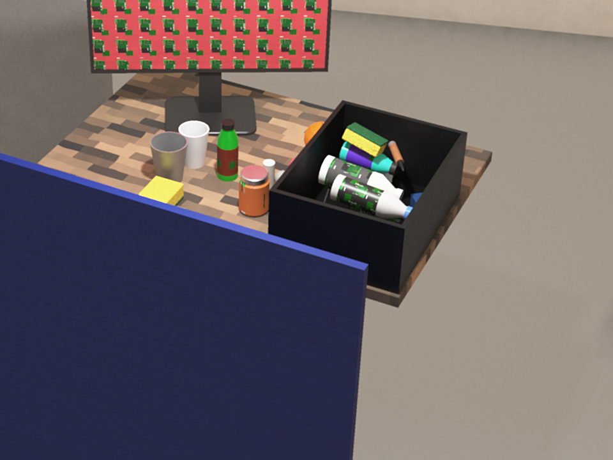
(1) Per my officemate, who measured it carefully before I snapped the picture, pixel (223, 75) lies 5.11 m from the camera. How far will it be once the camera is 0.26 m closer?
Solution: 4.85 m
